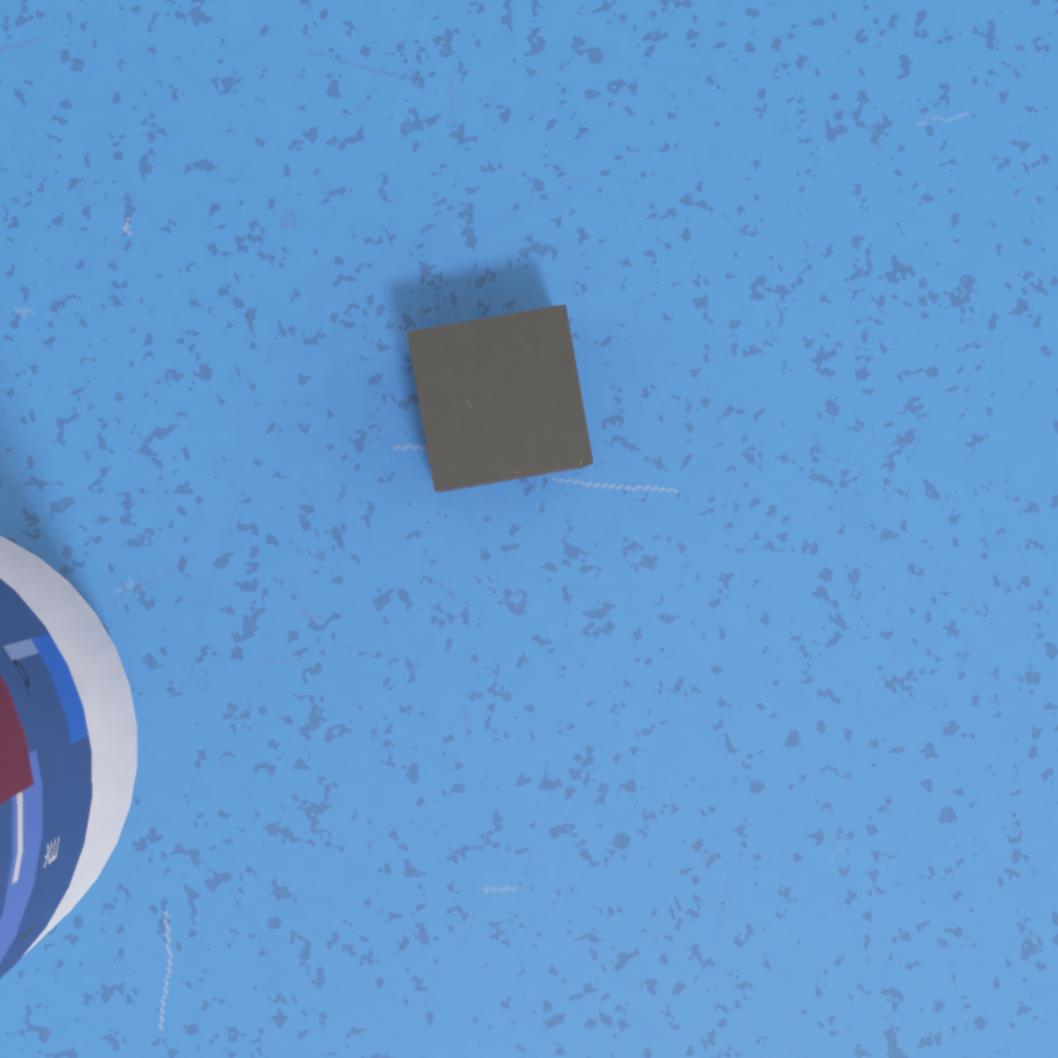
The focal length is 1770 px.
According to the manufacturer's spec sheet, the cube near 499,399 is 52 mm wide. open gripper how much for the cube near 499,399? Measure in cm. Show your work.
True size: about 5.2 cm (from the question)
Answer: 5.2 cm
